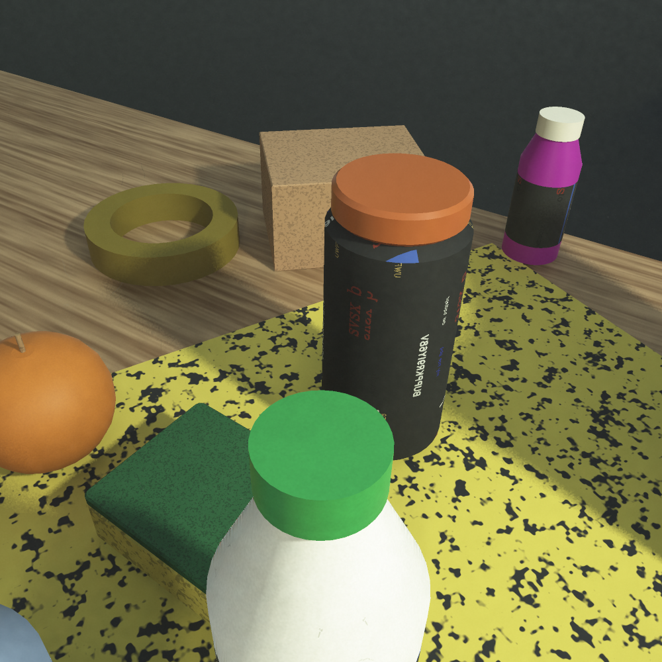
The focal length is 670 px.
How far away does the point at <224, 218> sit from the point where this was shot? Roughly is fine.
20 inches
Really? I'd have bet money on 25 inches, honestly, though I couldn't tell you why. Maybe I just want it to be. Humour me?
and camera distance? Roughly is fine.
20 inches
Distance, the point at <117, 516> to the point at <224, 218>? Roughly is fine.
11 inches
